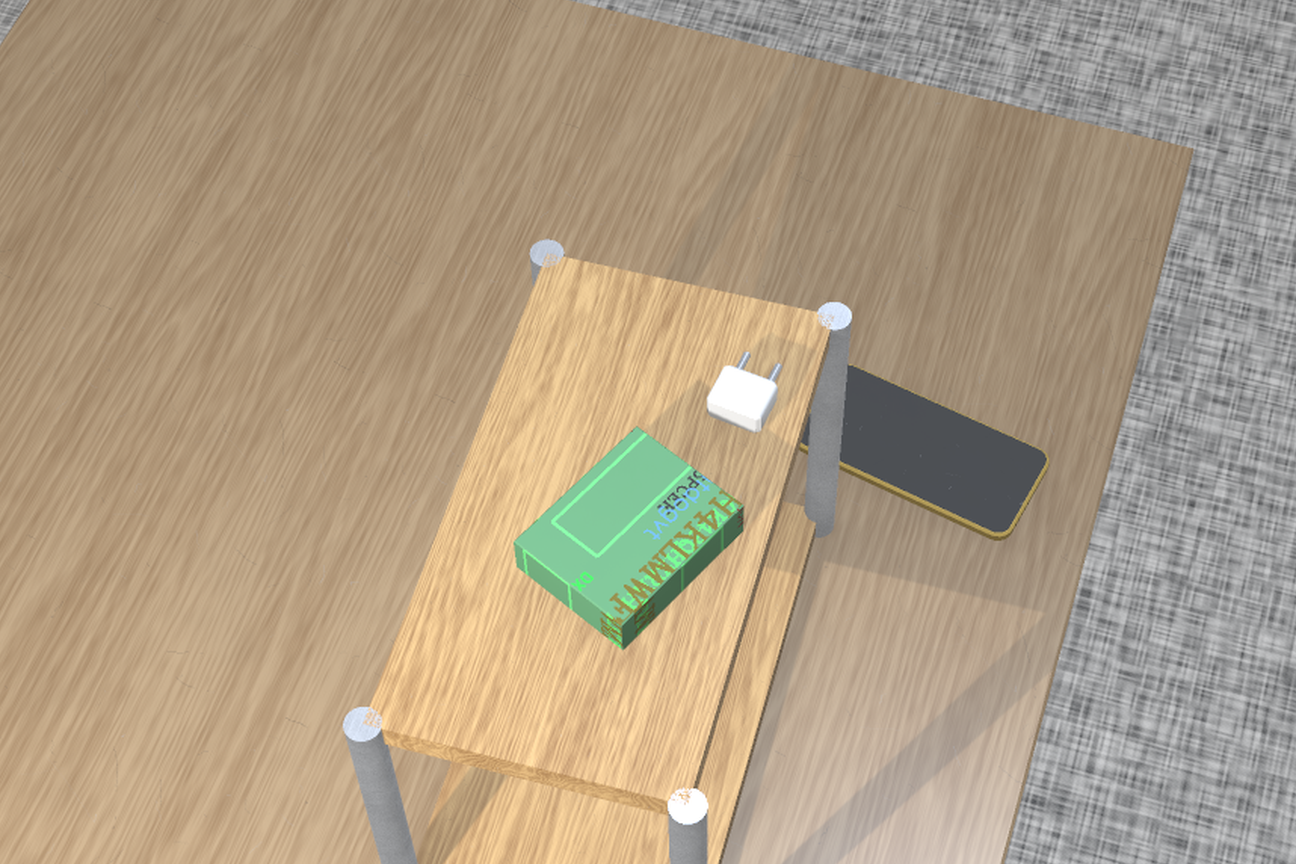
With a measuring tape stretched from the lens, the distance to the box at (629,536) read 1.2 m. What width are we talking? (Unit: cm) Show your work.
Distance from the camera ≈ 120.0 cm (your figure)
Endpoints: (562, 601), (694, 470)
Apparent size = √((694 - 562)² + (601 - 470)²) = 186 px
Focal length ≈ 2380 px
Physical size = distance from the camera × apparent size / focal length = 120.0 × 186 / 2380 = 9.4 cm
